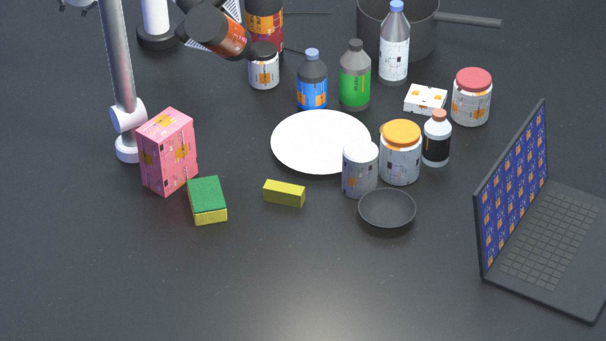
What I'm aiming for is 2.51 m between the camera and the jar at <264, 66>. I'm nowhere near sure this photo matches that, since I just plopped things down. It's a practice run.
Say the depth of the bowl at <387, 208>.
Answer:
2.23 m
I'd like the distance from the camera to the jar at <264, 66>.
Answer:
2.48 m
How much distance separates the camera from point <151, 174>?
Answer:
2.24 m
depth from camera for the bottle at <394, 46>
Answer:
2.47 m
